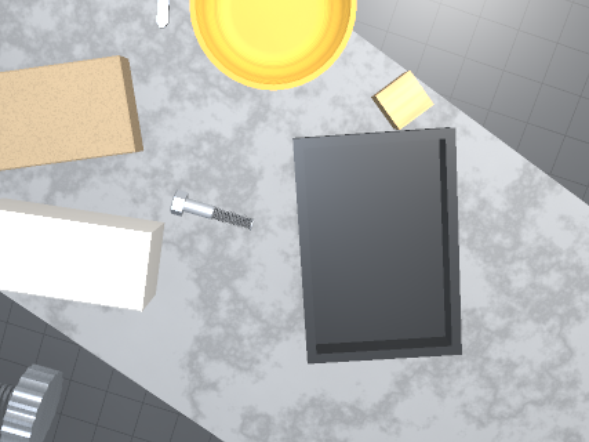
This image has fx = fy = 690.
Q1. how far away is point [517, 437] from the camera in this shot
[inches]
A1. 16.3 in

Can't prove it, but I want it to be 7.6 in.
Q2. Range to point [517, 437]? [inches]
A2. 16.3 in

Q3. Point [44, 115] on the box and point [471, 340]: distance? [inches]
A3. 10.7 in

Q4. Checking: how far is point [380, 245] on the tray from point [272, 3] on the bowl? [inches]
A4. 5.8 in

